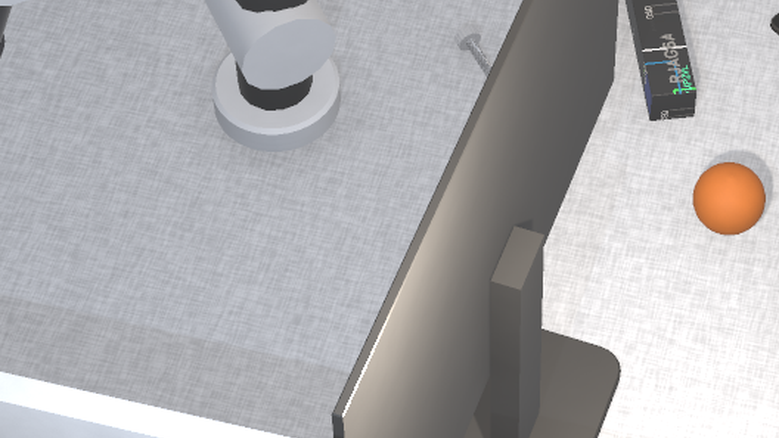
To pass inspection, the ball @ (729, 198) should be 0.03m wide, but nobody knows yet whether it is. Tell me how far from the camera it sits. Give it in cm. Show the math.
Actual size: about 6.4 cm
Opposite edges: (694, 199), (764, 199)
Size in pixels = 764 - 694 = 70 px
Focal length: about 2570 px
Distance from the camera = focal length * actual size / size in pixels = 2570 * 6.4 / 70 = 235.0 cm
